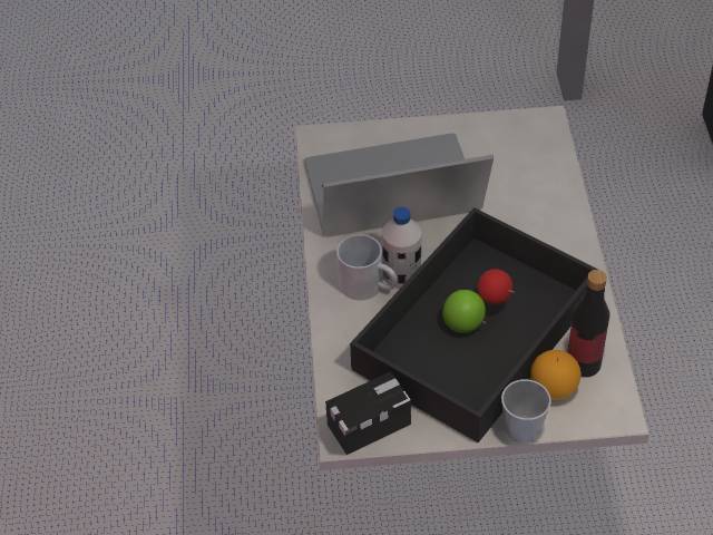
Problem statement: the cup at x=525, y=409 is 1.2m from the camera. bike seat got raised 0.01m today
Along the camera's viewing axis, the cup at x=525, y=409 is 1.2m out.
